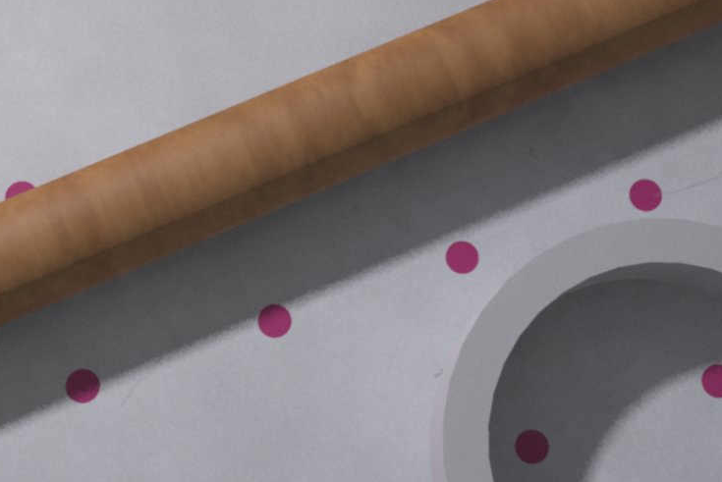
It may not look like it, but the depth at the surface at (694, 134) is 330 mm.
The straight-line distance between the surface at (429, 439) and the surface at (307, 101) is 64 mm.
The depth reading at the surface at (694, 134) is 330 mm.
